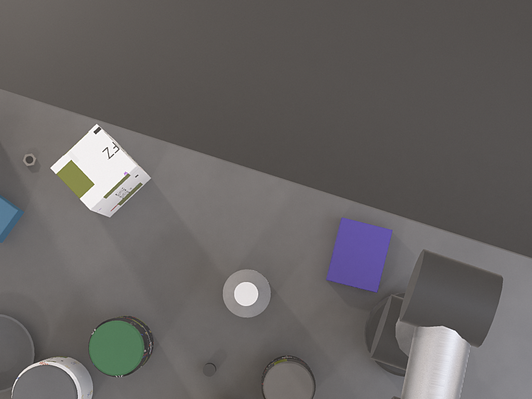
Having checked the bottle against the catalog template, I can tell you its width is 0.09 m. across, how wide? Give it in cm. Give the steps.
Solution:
Actual span = 9.0 cm (from the question)
Answer: 9.0 cm
